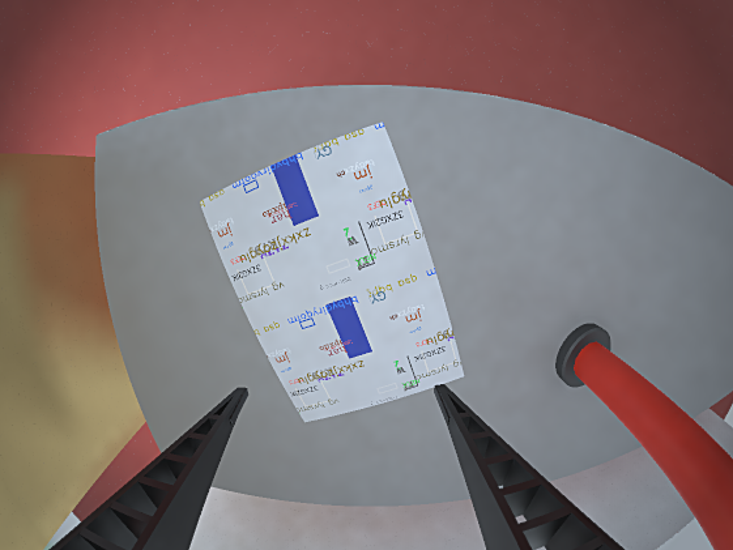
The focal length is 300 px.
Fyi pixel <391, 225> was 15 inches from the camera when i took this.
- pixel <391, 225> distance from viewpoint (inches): 15
